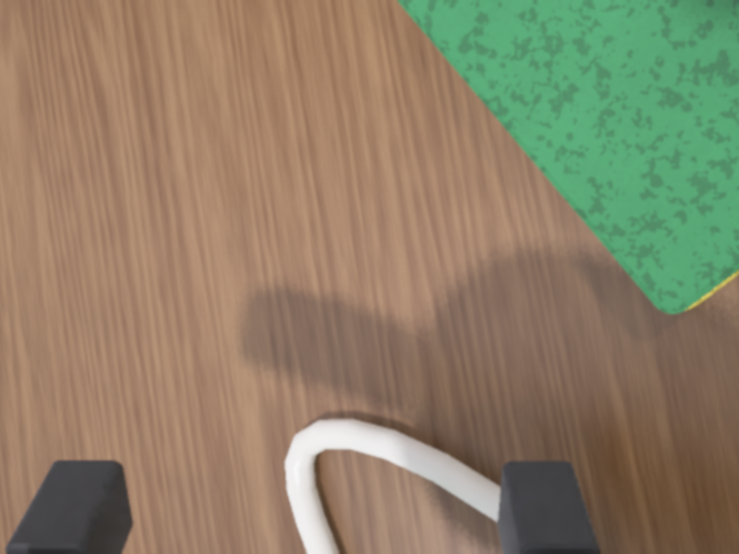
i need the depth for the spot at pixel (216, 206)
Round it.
19 cm

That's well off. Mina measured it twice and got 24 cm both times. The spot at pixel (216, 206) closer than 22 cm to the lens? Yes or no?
no

